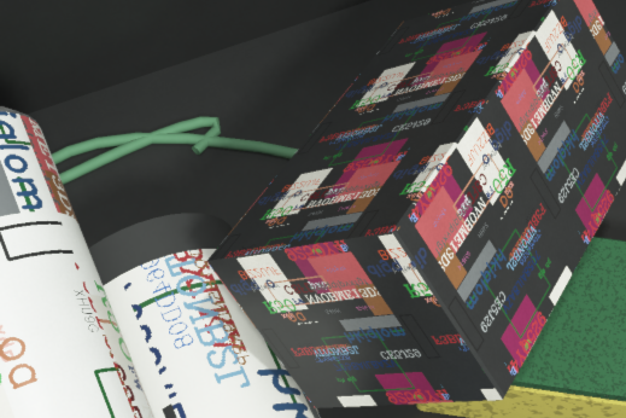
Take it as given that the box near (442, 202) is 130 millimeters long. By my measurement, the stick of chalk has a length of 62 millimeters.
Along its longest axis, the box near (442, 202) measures 130 millimeters.
